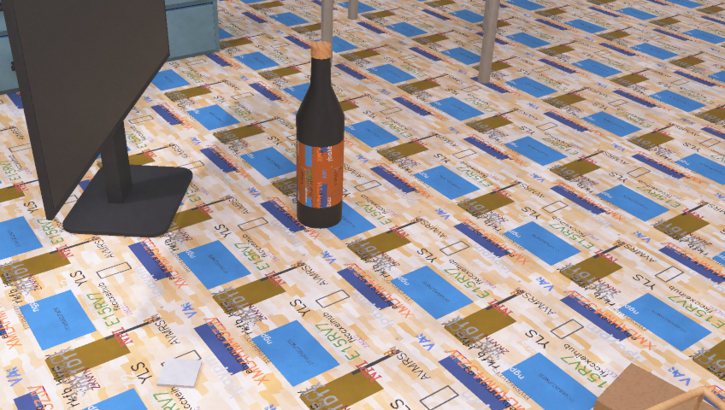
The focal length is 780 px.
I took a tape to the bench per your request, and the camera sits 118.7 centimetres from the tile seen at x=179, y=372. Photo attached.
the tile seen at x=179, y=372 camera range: 118.7 centimetres
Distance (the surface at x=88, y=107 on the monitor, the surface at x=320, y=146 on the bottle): 41.4 centimetres
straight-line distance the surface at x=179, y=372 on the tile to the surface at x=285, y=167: 67.6 centimetres
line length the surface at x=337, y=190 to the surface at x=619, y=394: 64.7 centimetres
